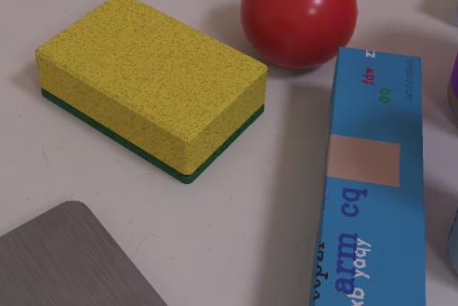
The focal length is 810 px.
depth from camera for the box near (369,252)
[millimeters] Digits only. 328
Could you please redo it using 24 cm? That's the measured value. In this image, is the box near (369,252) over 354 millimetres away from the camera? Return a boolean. false
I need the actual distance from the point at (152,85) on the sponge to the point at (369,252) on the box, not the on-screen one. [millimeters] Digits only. 103
